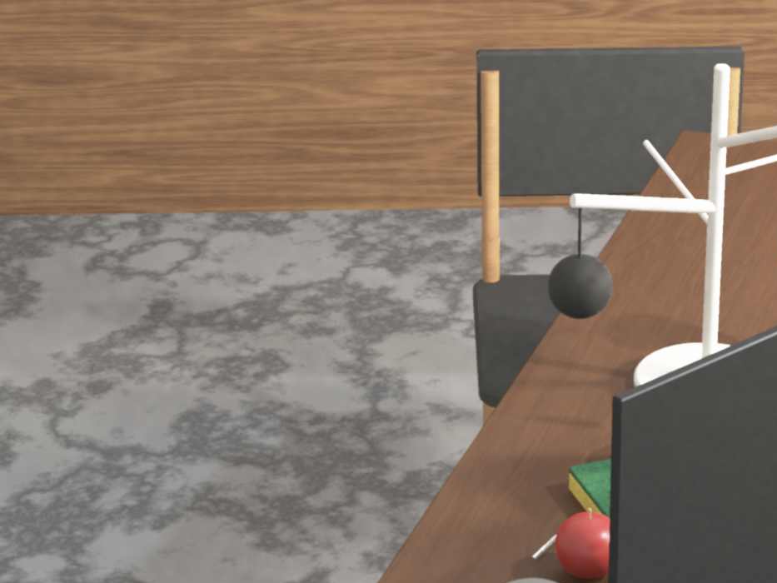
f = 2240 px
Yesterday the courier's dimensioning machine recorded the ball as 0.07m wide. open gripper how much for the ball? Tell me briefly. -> You said it's 0.07m.
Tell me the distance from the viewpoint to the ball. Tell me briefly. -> The depth is 2.43m.
